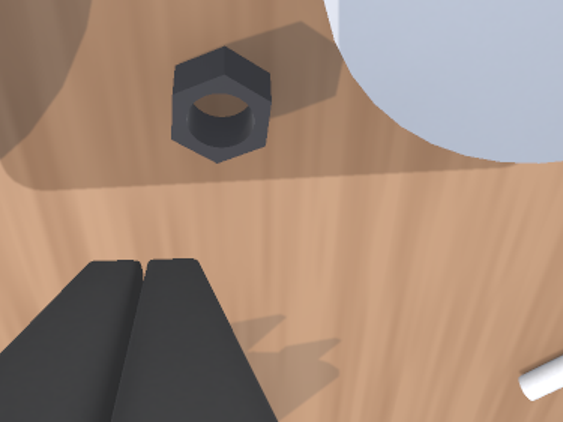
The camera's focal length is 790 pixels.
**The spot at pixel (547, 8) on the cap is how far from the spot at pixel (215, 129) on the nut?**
Estimated: 4.8 centimetres.

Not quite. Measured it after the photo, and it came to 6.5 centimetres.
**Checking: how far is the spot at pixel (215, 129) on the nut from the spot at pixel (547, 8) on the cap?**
It comes to 6.5 centimetres.

